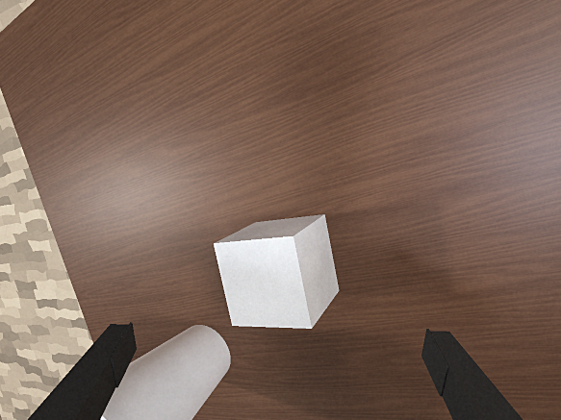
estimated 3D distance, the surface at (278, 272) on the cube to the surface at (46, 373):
14.9 inches
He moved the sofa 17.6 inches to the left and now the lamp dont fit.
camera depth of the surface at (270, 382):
11.5 inches
